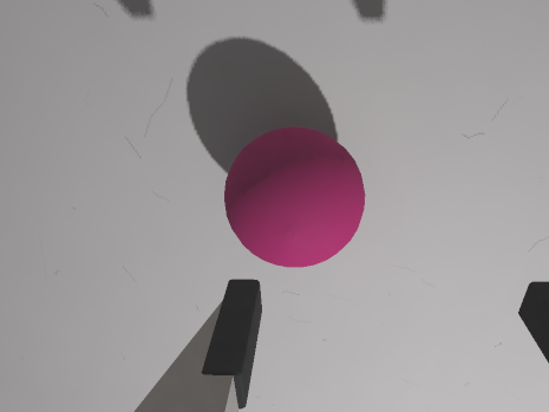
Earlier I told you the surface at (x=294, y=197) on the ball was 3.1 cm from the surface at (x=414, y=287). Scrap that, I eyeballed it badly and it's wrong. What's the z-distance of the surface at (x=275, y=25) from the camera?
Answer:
15.7 cm
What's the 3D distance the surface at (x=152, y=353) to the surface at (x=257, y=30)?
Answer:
20.3 cm
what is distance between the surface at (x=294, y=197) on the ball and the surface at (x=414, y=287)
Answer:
11.8 cm
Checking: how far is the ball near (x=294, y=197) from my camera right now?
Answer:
13.1 cm
